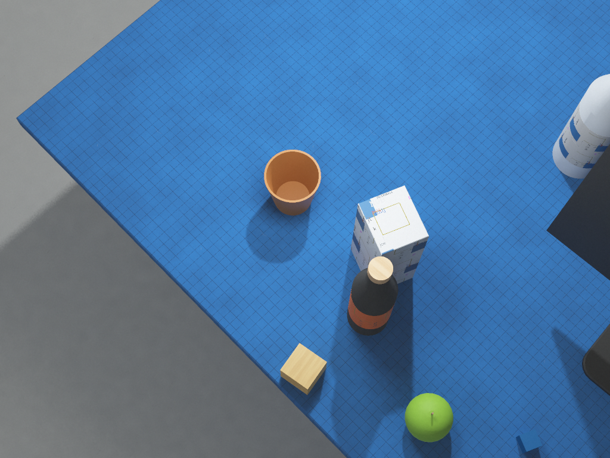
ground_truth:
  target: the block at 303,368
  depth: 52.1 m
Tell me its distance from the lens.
That 52.1 m doesn't fit this picture. I'd estimate 52.1 inches.
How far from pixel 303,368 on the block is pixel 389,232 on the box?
~9.1 inches
